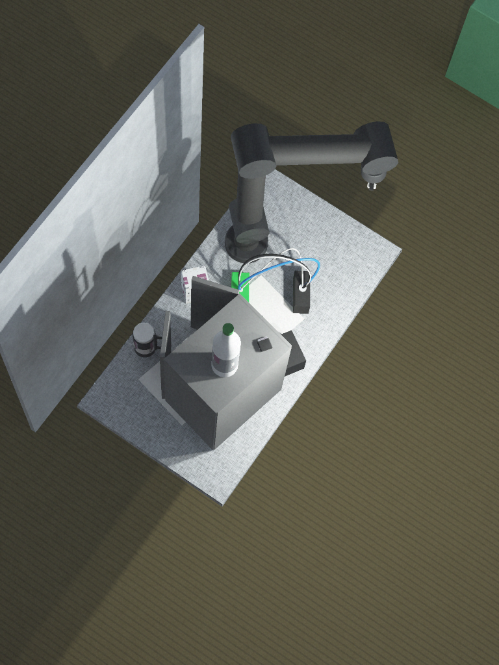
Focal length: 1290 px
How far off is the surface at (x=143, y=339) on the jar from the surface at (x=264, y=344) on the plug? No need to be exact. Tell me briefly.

Roughly 0.5 metres in a straight line.

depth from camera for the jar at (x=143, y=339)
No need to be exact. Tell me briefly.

It's 4 metres away.

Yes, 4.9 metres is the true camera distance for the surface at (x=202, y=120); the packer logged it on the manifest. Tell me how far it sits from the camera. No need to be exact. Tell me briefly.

It's 4.9 metres away.

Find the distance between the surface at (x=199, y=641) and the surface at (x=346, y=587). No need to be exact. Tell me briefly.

Straight line: 0.5 metres.

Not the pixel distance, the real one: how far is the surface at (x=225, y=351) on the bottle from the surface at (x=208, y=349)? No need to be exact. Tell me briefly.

I get 0.2 metres.

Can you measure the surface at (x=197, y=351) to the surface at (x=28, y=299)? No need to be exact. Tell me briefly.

Straight line: 0.5 metres.

